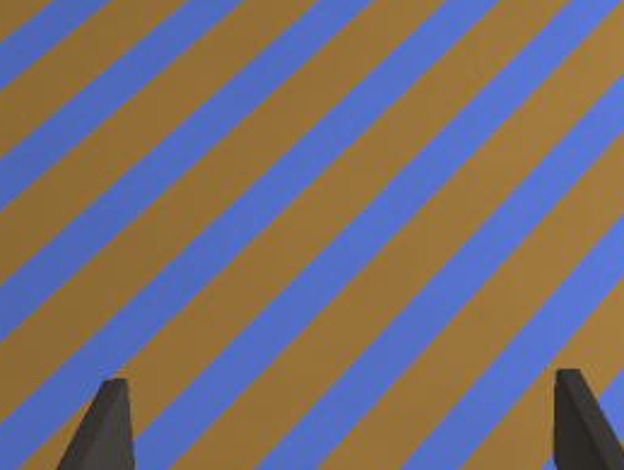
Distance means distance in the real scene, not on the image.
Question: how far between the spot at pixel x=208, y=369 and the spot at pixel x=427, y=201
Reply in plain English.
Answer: As the crow flies, the spot at pixel x=208, y=369 to the spot at pixel x=427, y=201 is 0.087 metres.

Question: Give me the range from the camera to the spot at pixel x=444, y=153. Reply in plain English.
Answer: The spot at pixel x=444, y=153 sits 0.321 metres from the camera.

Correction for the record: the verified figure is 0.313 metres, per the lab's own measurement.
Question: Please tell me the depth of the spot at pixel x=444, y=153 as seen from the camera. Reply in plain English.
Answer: The range from the camera to the spot at pixel x=444, y=153 is 0.313 metres.

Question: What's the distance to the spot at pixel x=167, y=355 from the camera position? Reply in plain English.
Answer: In camera coordinates, the spot at pixel x=167, y=355 has a depth of 0.288 metres.

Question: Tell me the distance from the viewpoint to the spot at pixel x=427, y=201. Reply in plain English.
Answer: Measured from the camera, the spot at pixel x=427, y=201 is 0.308 metres away.

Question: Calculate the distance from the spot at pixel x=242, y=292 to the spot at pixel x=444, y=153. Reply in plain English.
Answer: The vector from the spot at pixel x=242, y=292 to the spot at pixel x=444, y=153 has a length of 0.078 metres.

